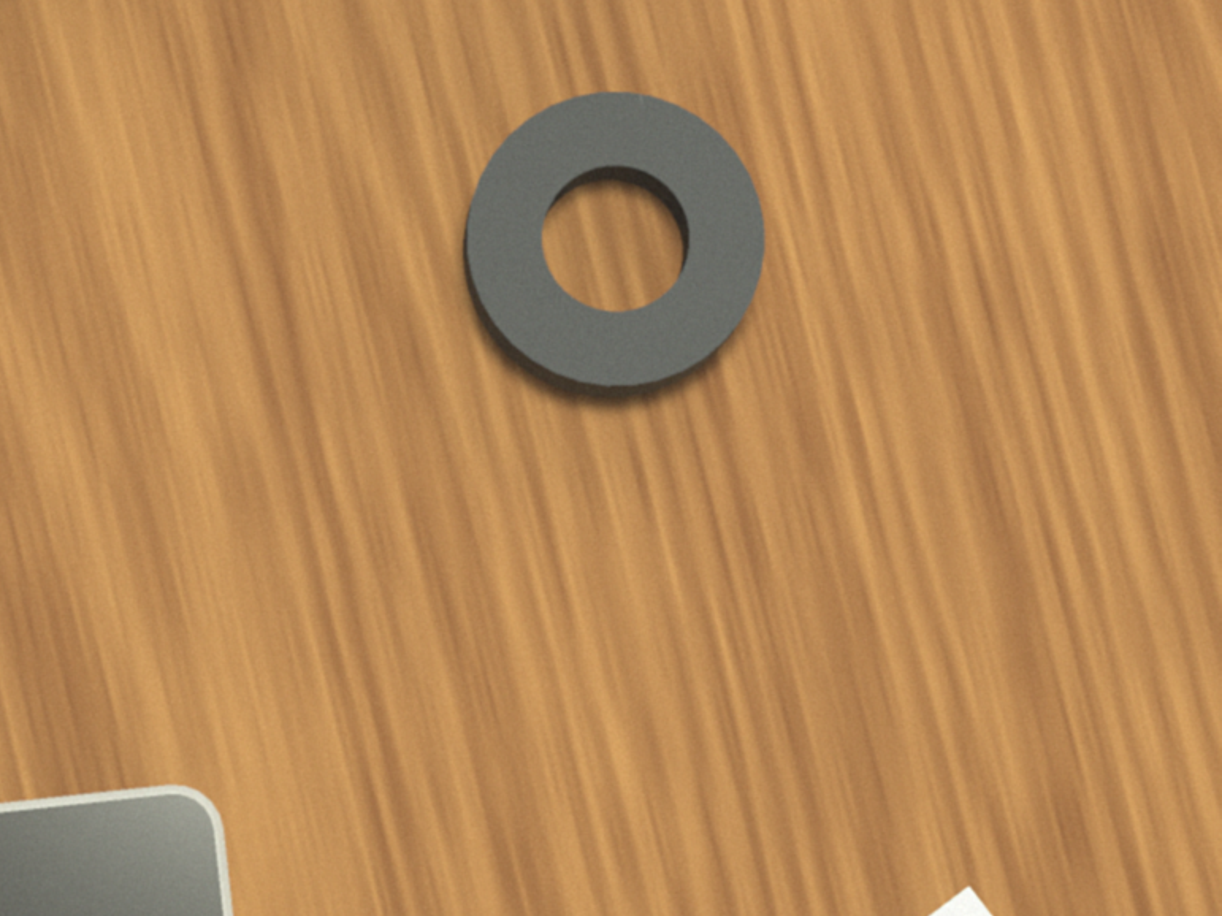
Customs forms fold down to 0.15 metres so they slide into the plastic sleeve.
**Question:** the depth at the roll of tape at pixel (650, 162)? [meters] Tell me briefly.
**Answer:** The roll of tape at pixel (650, 162) has a depth from the camera of 1.37 metres.

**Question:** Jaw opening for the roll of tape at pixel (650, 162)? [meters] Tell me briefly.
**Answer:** The roll of tape at pixel (650, 162) measures 0.06 metres across.

